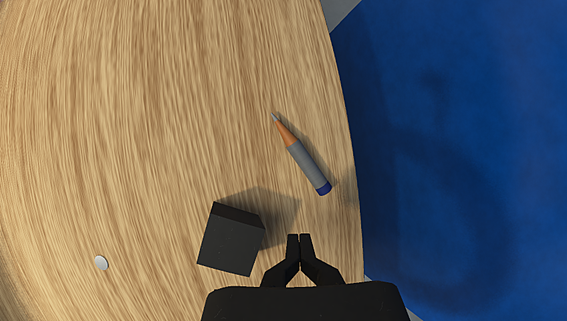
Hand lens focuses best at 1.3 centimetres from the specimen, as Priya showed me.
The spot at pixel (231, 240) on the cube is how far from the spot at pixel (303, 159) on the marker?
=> Approximately 11.7 centimetres.
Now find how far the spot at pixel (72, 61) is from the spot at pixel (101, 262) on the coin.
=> Approximately 27.1 centimetres.
